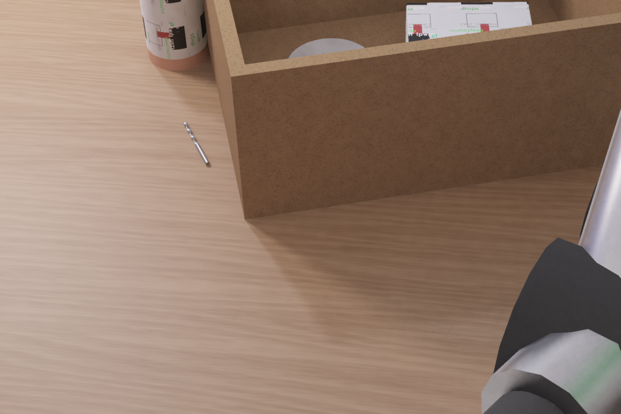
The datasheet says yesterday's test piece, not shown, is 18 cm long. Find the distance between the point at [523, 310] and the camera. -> Close to 57 cm.
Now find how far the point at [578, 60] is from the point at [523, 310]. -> 53.4 cm
